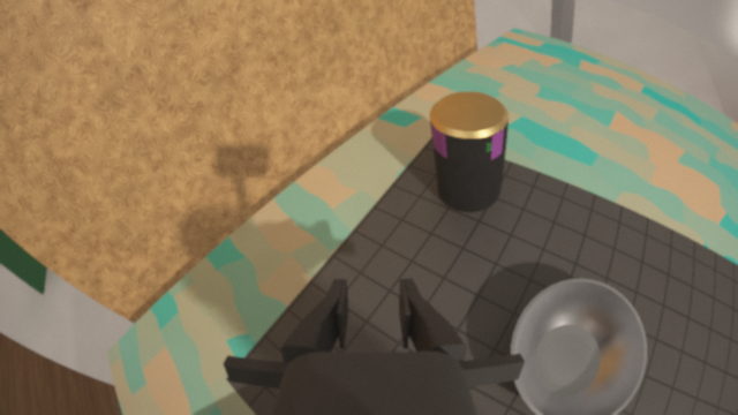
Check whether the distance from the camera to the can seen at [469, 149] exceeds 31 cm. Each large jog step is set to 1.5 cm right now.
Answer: No.
